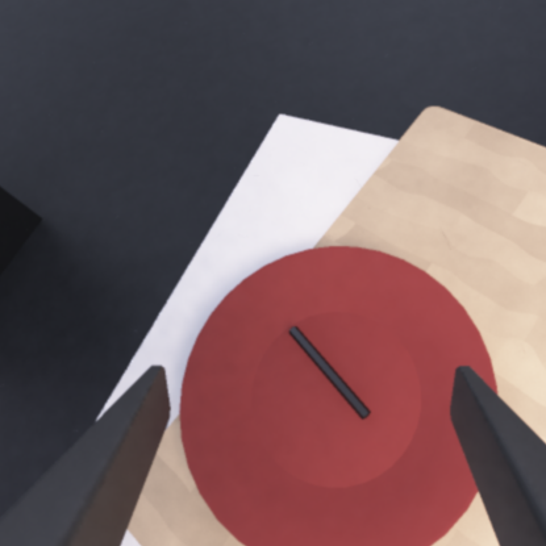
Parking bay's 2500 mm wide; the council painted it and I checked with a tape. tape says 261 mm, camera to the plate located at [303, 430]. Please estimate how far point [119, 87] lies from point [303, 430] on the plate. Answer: It comes to 1720 mm.
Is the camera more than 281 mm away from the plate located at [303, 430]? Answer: no
